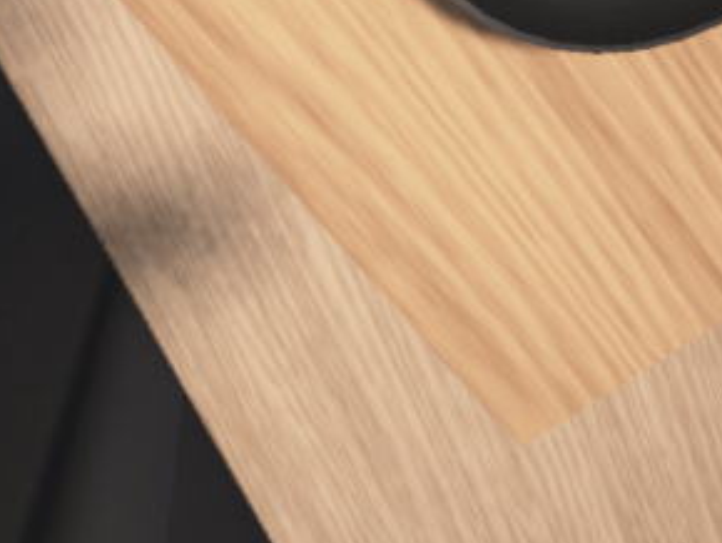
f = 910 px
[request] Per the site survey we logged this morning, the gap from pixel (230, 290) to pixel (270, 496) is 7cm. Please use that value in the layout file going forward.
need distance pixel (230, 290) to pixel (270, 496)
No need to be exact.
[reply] 7cm
